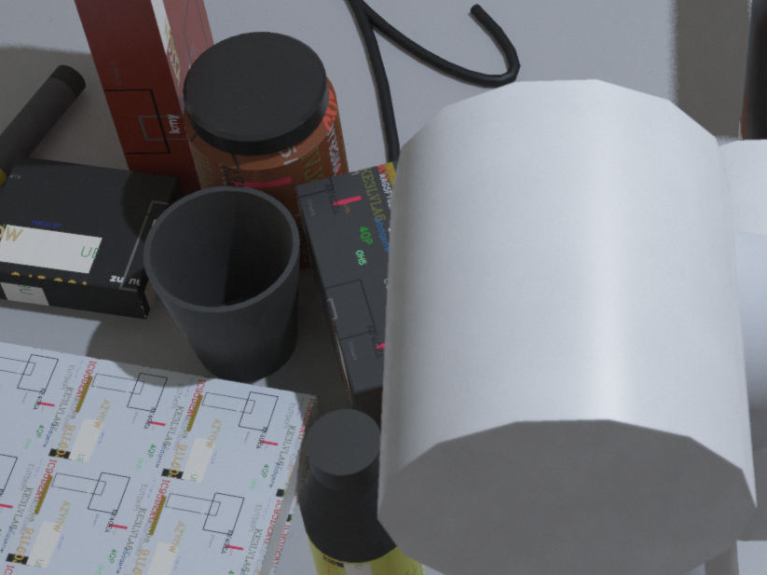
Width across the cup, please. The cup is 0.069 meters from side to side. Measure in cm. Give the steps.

True size ≈ 6.9 cm (from the question)
There's nothing to calculate: the width is 6.9 cm.
